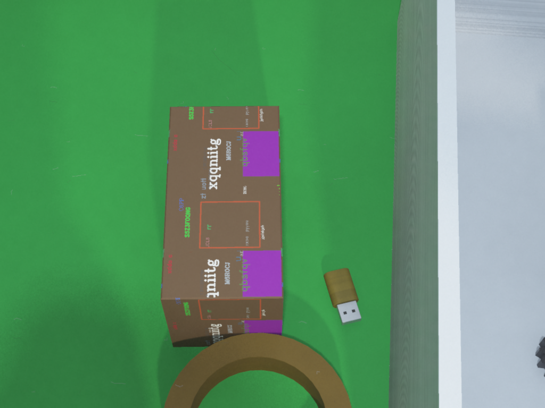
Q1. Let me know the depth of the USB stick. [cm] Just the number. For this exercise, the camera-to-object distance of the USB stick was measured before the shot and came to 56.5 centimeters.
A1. 56.5

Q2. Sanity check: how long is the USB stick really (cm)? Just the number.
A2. 3.5

